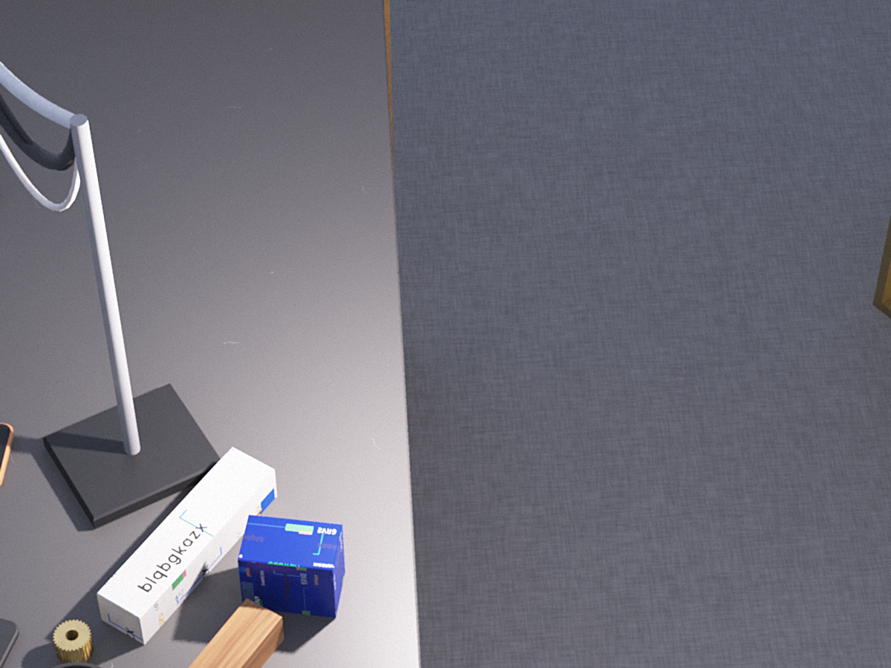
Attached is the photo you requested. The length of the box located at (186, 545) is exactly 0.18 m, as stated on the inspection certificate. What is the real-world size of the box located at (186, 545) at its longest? You said it's 0.18 m.
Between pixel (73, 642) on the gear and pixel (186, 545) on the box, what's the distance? Straight line: 0.12 m.
